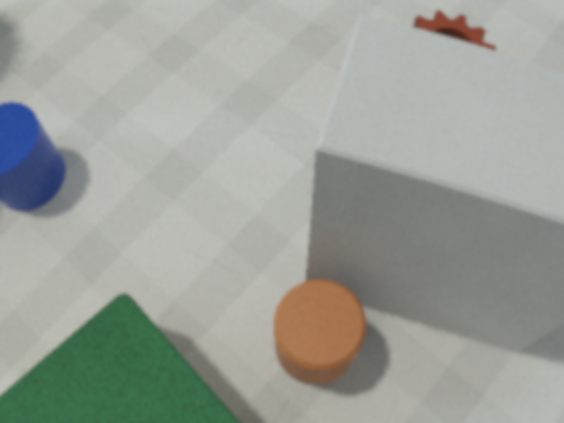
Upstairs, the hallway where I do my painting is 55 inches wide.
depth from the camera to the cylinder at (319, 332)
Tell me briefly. Maybe 6.3 inches.
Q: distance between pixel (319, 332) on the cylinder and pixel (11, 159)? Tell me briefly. approx 4.5 inches
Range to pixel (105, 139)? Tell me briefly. Looks like 8.7 inches.
